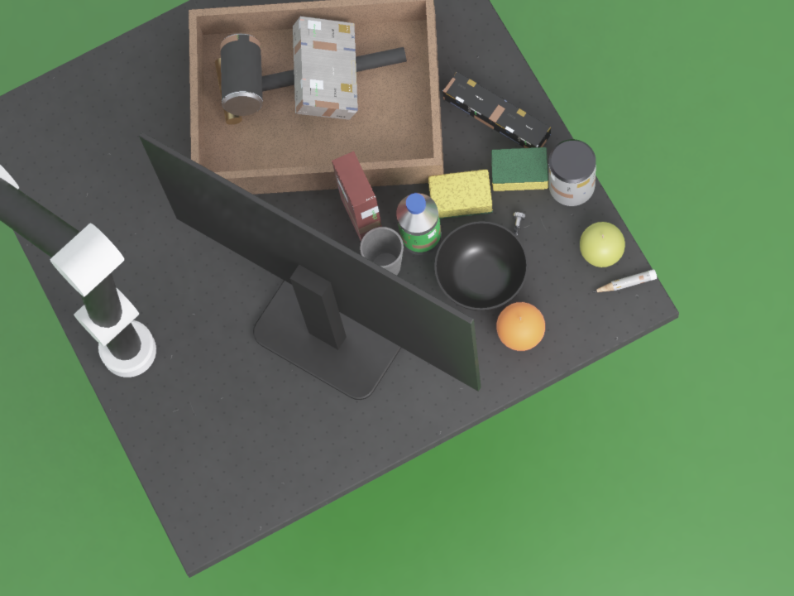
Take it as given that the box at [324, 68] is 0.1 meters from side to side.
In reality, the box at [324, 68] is 0.1 meters wide.
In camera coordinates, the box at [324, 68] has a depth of 3.6 meters.
